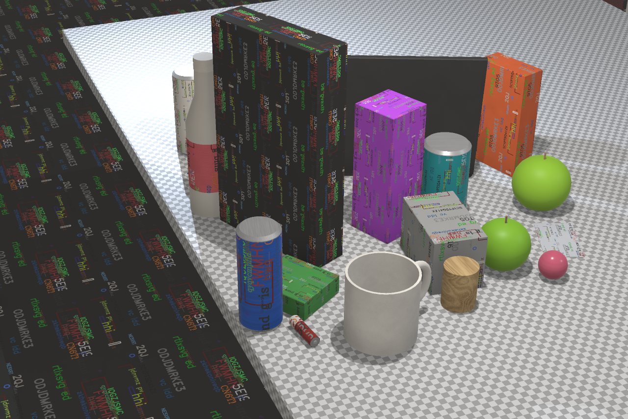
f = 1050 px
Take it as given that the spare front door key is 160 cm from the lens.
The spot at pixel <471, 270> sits 127 cm from the camera.
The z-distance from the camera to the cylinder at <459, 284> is 126 cm.
